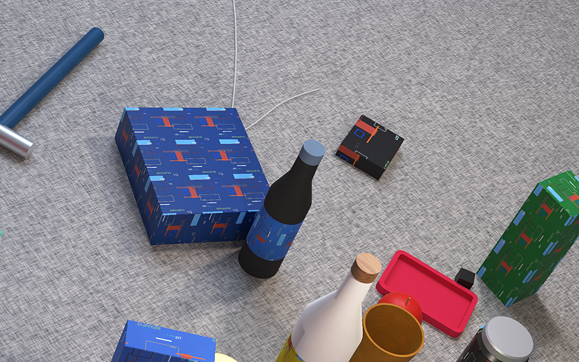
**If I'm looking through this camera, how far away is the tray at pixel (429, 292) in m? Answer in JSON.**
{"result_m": 1.76}

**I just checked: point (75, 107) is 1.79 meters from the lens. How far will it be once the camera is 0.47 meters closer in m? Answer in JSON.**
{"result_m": 1.32}

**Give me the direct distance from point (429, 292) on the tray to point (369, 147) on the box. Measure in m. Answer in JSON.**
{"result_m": 0.27}

